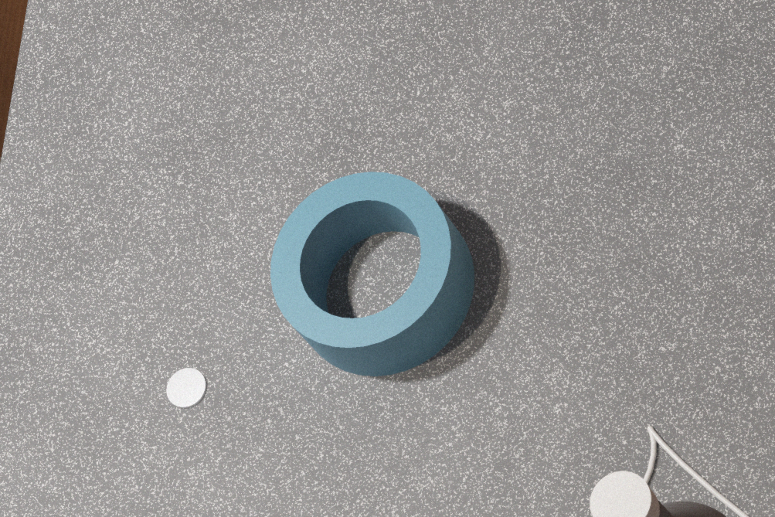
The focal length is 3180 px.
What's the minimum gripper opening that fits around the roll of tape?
0.4 feet wide.
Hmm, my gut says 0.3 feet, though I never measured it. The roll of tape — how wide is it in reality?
Maybe 0.4 feet.
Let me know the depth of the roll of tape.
About 6.3 feet.
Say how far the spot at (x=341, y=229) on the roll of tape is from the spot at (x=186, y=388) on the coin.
0.4 feet
